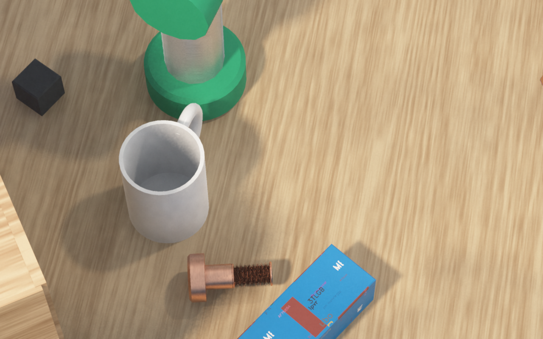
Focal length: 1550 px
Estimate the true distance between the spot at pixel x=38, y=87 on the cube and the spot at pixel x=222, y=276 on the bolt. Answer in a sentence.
The distance from the spot at pixel x=38, y=87 on the cube to the spot at pixel x=222, y=276 on the bolt is 23 centimeters.

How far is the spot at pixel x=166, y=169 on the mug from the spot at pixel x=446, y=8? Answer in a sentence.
Between the spot at pixel x=166, y=169 on the mug and the spot at pixel x=446, y=8, the distance is 28.9 centimeters.

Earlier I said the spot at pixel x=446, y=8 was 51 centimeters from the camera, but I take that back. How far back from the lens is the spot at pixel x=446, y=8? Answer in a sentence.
The spot at pixel x=446, y=8 has a depth from the camera of 134.5 centimeters.

